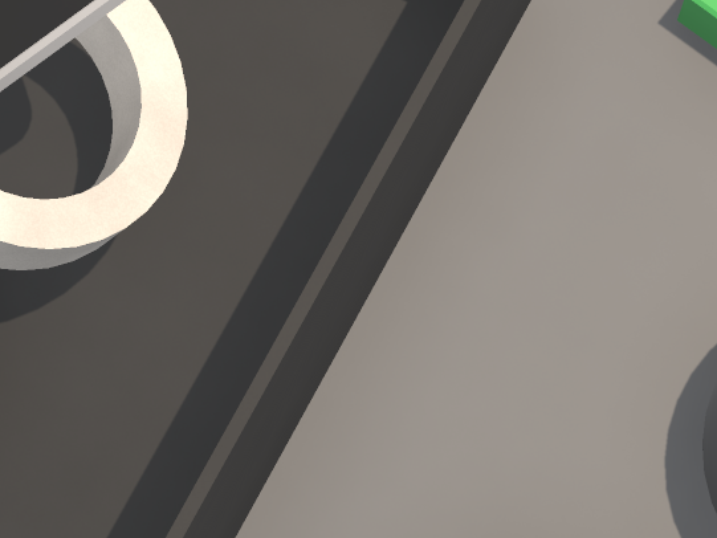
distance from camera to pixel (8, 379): 948 mm
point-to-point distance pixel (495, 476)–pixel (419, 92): 155 mm
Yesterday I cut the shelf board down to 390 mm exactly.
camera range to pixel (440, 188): 970 mm
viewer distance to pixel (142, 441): 942 mm
